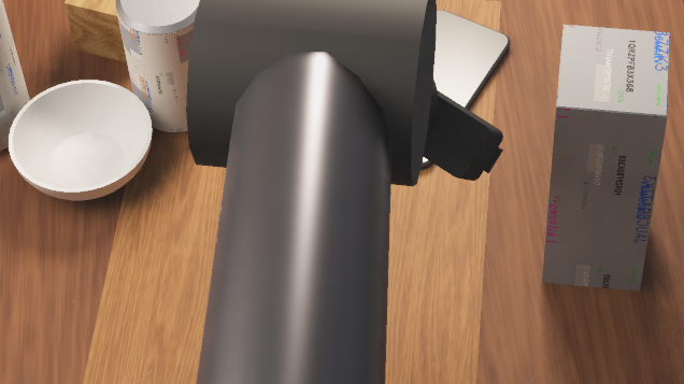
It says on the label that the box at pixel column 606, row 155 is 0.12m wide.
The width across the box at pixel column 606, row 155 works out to 0.12m.
